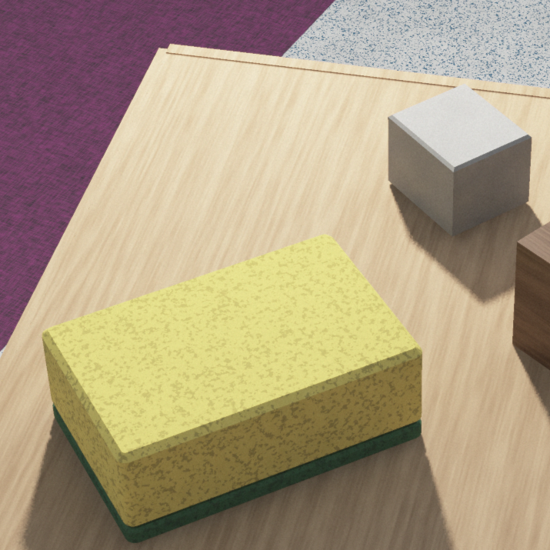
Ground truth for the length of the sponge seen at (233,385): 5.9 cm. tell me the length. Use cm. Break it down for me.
Actual span = 5.9 cm (given)
So the length is 5.9 cm.
